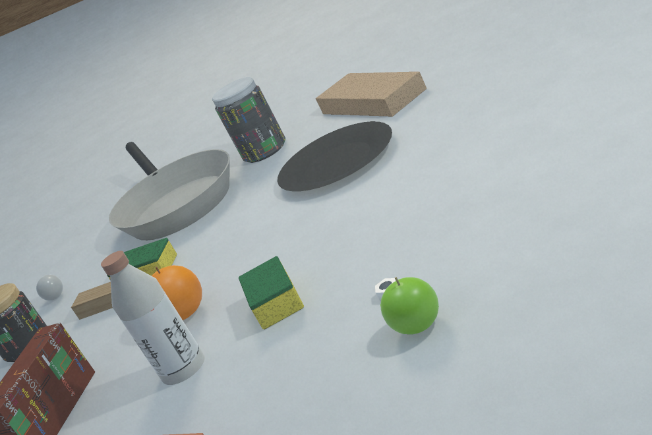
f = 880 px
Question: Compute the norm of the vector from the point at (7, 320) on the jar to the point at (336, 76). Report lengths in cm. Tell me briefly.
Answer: Straight line: 83.5 centimetres.

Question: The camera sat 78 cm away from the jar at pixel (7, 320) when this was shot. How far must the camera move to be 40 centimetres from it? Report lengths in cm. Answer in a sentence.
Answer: Going by the figure you gave, it's 38 centimetres.

